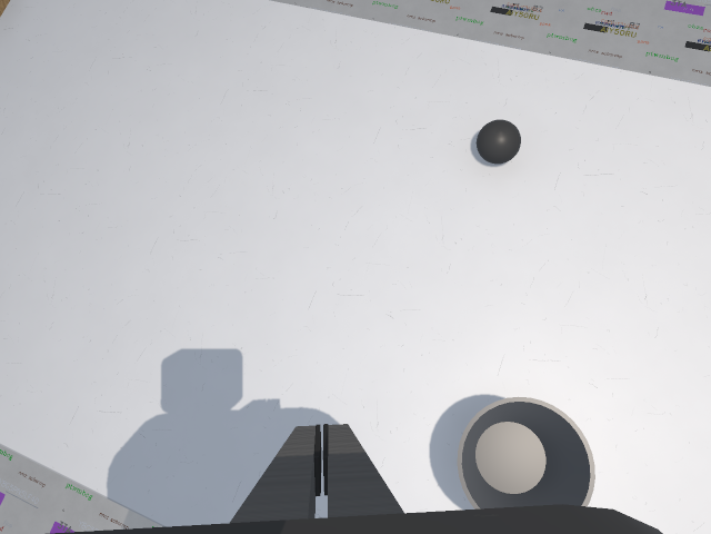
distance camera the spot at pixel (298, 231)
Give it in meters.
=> 0.518 meters
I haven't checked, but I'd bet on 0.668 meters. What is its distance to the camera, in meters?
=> 0.518 meters
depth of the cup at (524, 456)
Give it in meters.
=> 0.426 meters
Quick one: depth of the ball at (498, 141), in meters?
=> 0.469 meters
